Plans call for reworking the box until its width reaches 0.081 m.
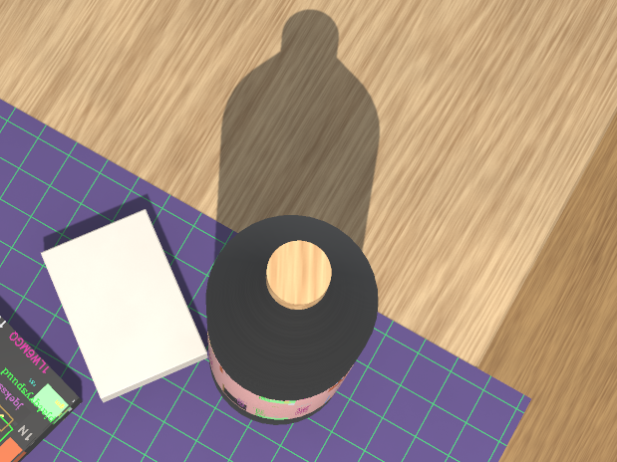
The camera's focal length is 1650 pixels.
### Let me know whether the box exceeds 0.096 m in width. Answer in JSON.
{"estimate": false}

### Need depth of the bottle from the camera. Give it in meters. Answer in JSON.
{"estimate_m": 0.787}

